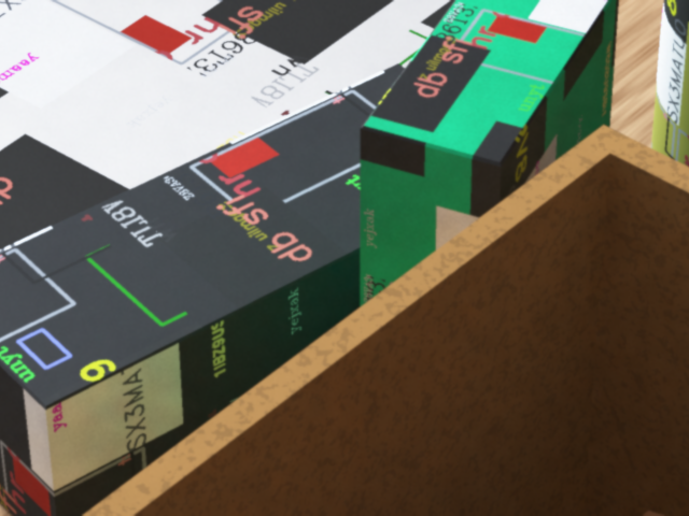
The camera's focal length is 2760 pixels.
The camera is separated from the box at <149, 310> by 85 centimeters.
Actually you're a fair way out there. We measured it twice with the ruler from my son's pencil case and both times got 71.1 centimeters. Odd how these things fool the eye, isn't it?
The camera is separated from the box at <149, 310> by 71.1 centimeters.
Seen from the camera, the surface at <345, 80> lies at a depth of 198.4 centimeters.
